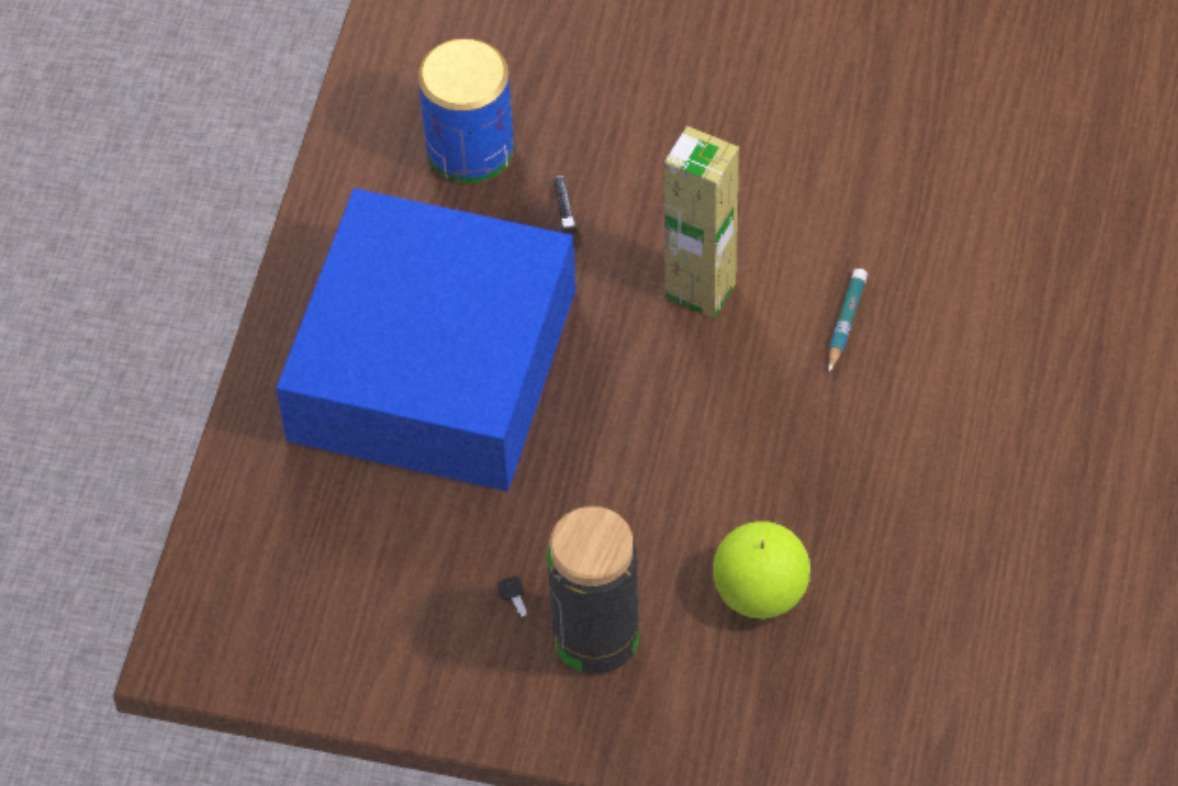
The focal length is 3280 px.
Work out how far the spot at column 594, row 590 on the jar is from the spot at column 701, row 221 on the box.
The distance from the spot at column 594, row 590 on the jar to the spot at column 701, row 221 on the box is 1.1ft.

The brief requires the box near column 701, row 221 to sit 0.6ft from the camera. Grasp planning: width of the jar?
In reality, the jar is 0.2ft wide.

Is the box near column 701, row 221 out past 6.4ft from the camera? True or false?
true

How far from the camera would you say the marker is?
The depth at the marker is 8.8ft.

